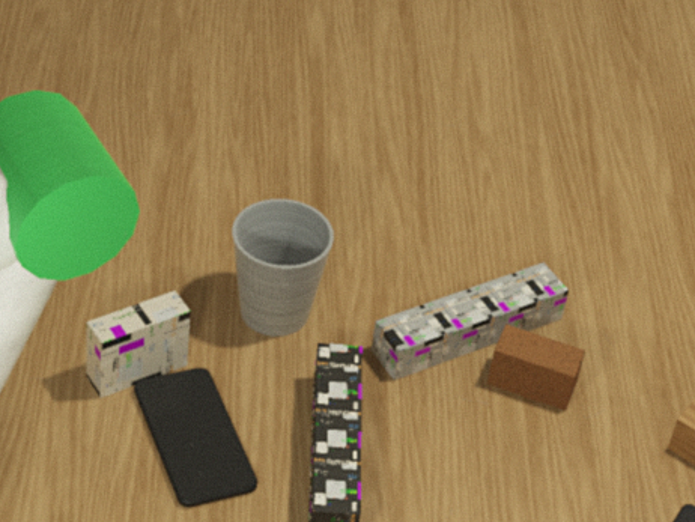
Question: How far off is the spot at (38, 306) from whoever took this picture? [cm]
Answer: 121.4 centimetres.

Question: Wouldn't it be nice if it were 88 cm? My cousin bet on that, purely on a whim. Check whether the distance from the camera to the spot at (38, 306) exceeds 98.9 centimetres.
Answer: Yes

